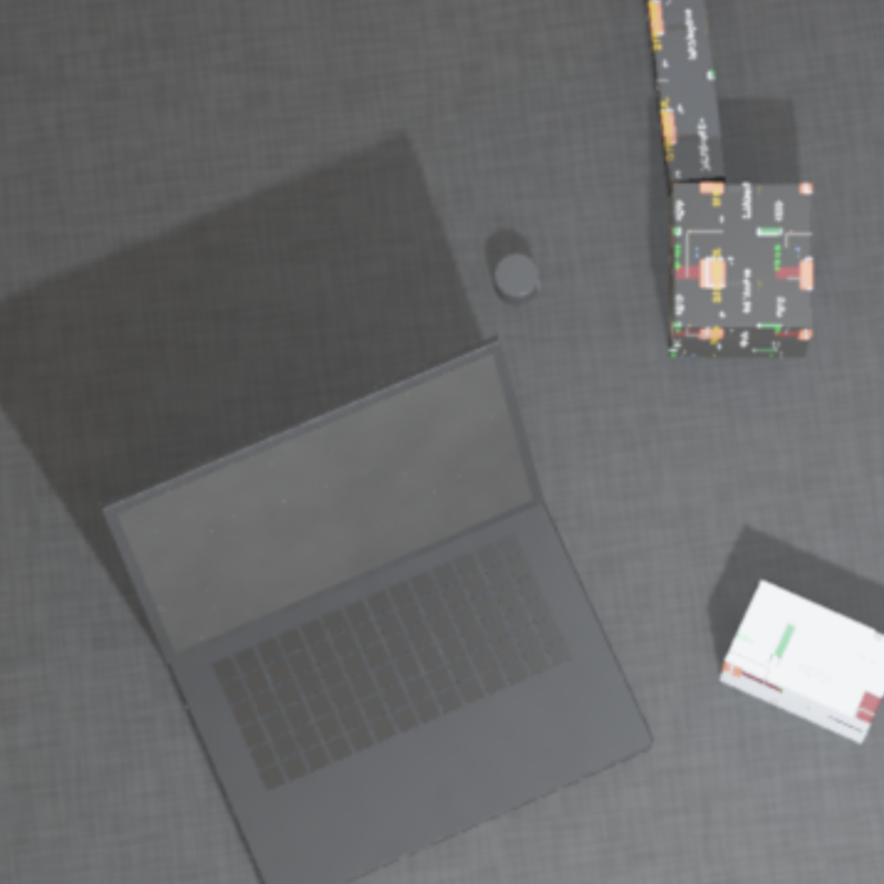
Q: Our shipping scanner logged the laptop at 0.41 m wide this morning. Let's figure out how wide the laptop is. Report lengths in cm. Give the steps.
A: True size ≈ 41.0 cm (your figure)
No estimate is needed, so the answer is 41.0 cm.
